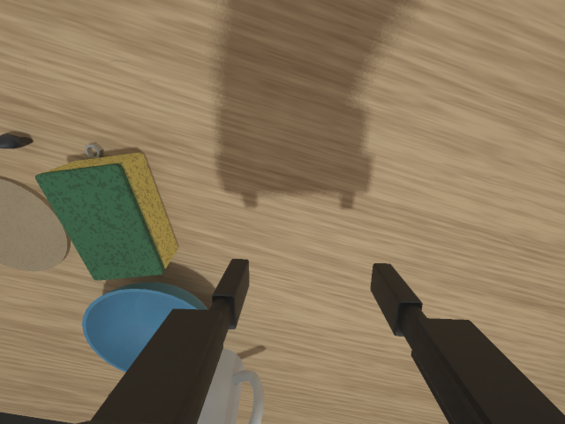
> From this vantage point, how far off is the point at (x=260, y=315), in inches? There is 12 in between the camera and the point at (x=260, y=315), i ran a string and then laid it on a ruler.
12 in.
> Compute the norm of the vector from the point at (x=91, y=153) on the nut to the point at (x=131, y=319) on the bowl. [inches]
~7.5 in.
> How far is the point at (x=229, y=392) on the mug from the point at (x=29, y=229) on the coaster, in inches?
~10.5 in.
